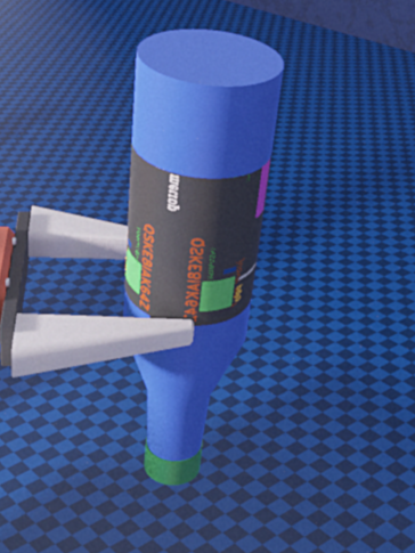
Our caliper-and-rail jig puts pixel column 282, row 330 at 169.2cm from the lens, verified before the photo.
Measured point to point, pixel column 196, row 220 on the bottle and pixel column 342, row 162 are 202.6cm apart.
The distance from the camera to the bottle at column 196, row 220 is 32.2cm.
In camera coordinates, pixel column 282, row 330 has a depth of 169.2cm.
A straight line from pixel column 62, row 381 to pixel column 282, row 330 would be 37.8cm long.
